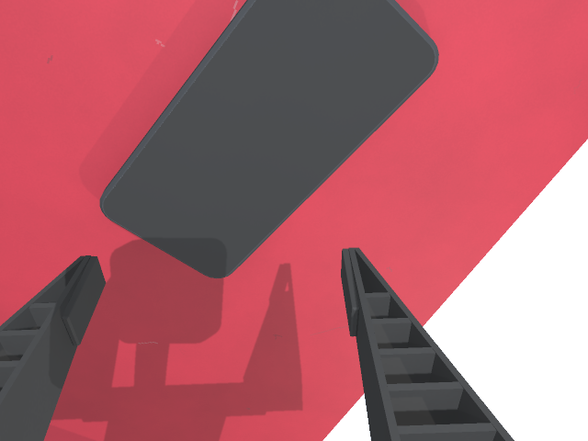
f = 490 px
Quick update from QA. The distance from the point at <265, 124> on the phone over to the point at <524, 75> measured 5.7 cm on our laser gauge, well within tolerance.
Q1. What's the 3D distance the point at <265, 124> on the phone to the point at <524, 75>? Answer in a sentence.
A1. It comes to 5.7 cm.

